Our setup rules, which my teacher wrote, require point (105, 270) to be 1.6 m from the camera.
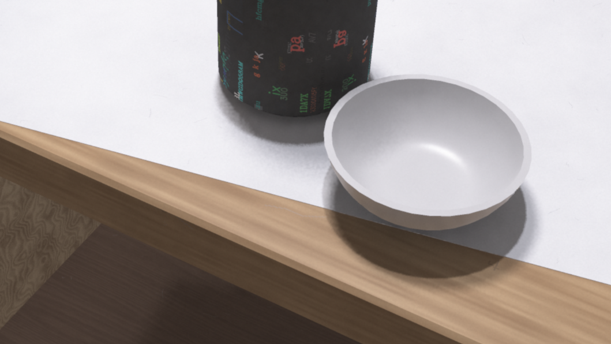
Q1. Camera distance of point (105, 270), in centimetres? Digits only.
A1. 145.4

